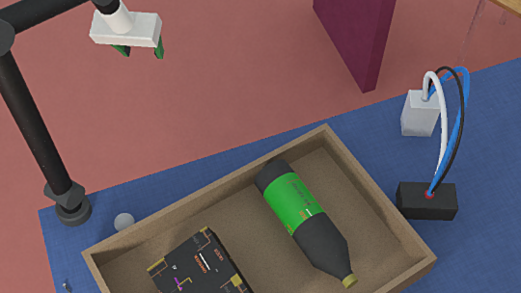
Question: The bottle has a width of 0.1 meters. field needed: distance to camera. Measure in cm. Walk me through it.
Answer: Actual size = 10.0 cm (from the question)
Edge pixels: (292, 237), (325, 214)
Size in pixels = √((325 − 292)² + (237 − 214)²) = 40 px
Focal length ≈ 650 px
Depth = focal length × actual size ÷ size in pixels = 650 × 10.0 ÷ 40 = 162.5 cm
